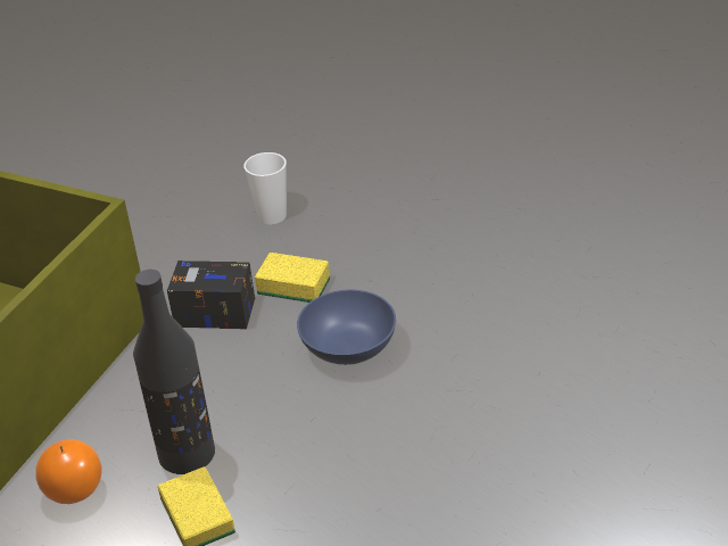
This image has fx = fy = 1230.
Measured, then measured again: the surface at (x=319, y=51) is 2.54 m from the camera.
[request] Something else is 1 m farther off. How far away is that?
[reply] 3.54 m
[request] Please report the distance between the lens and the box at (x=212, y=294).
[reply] 1.83 m
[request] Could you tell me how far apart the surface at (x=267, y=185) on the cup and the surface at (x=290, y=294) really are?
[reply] 0.21 m
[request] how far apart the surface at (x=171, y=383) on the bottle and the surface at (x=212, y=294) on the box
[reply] 0.31 m
